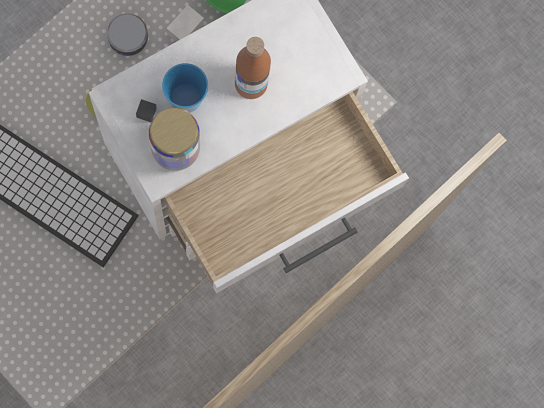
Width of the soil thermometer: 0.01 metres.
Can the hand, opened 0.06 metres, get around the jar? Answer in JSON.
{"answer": false}
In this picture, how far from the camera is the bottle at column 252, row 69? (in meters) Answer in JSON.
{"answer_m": 2.4}
